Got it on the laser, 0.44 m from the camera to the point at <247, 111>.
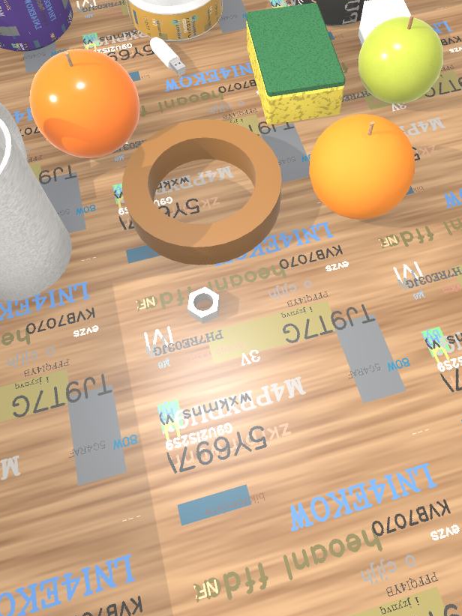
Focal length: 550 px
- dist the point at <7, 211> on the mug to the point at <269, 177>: 0.172 m
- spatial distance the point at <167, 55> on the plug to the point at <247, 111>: 0.086 m
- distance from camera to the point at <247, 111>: 0.44 m
